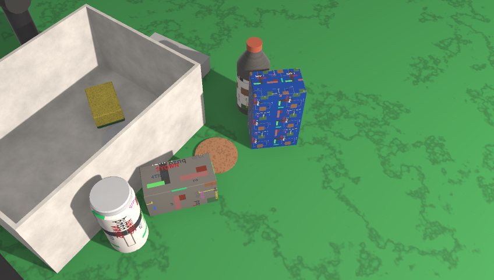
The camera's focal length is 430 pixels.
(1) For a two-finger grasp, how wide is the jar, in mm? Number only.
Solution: 63
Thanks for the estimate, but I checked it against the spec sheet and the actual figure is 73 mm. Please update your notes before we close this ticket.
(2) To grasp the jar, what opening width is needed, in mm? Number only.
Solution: 73
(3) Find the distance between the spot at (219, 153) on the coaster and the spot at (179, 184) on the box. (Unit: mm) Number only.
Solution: 169
